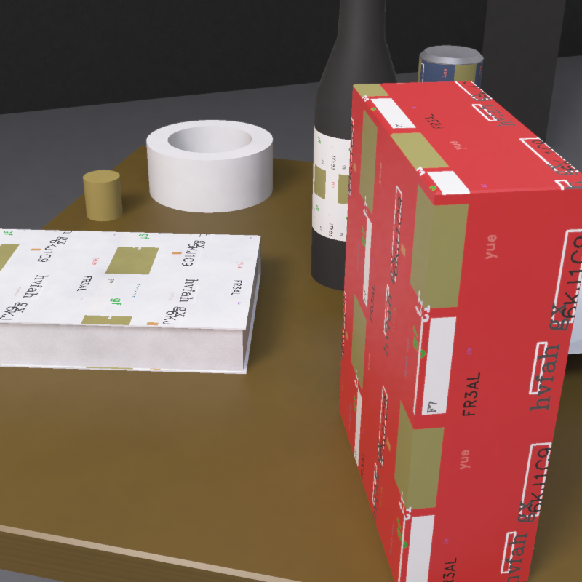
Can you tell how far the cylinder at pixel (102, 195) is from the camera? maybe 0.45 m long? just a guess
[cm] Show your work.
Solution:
Physical size ~ 4.2 cm
Opposite edges: (100, 170), (105, 220)
Size in pixels = sqrt((105 - 100)**2 + (220 - 170)**2) = 50 px
Focal length ~ 920 px
Depth = focal length * physical size / size in pixels = 920 * 4.2 / 50 = 77.3 cm
